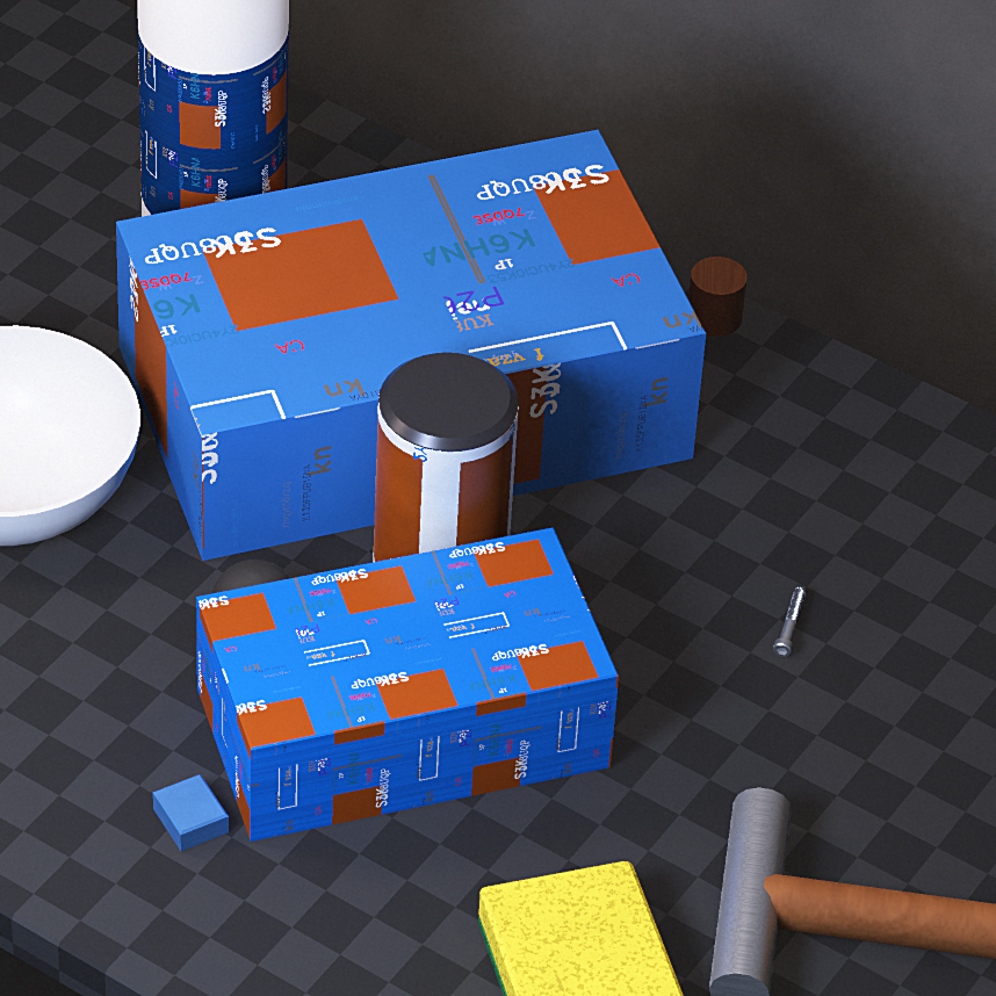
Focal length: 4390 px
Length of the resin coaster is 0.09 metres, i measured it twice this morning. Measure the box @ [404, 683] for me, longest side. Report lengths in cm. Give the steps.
Depth ≈ 204.7 cm
Edges: (209, 722), (602, 641)
Size in the image = √((602 − 209)² + (722 − 641)²) = 401 px
Real size = depth × size in the image / focal length = 204.7 × 401 / 4390 = 18.7 cm
